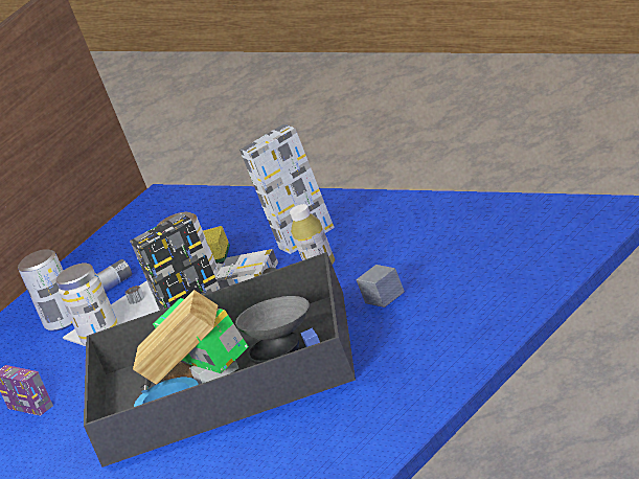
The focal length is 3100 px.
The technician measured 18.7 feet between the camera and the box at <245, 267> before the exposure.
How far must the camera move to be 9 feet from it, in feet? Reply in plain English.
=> That would be 9.7 feet.
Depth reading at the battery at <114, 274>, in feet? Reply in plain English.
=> 19.3 feet from the camera.
